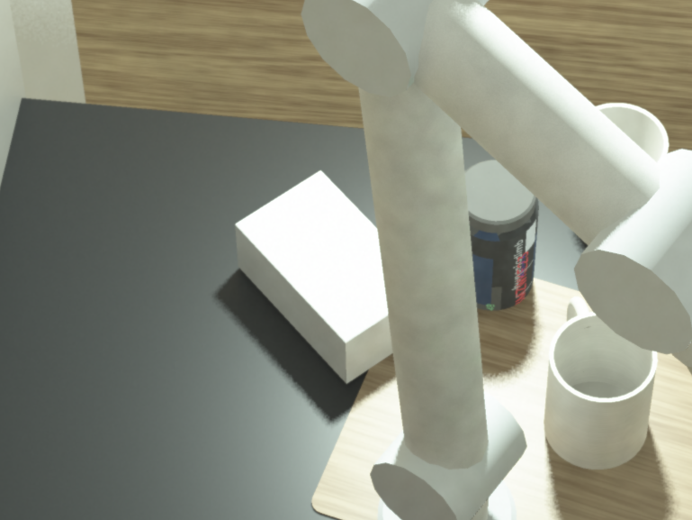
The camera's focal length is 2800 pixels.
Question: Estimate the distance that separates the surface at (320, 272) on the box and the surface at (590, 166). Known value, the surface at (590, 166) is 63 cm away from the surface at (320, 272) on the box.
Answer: 63 cm

